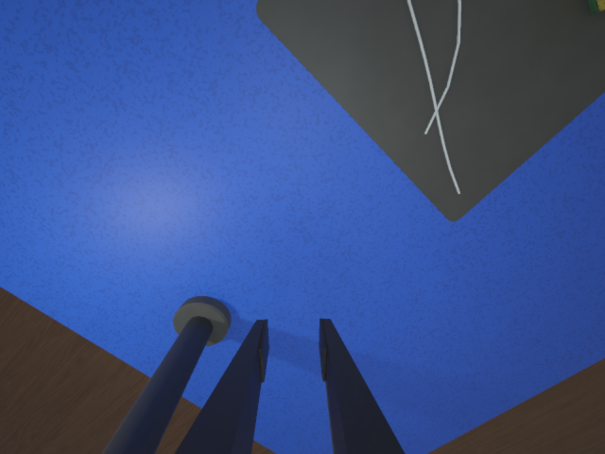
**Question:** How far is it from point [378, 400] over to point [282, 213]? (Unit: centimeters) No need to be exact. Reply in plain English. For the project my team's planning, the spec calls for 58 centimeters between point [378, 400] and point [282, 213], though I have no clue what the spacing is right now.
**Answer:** roughly 45 centimeters

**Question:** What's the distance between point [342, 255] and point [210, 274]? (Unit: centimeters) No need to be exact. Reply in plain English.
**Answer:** It comes to 22 centimeters.

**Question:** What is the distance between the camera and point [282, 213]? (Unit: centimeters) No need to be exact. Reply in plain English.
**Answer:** I'd say 32 centimeters.

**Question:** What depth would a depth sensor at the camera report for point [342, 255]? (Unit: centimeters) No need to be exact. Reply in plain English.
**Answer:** 35 centimeters from the camera.

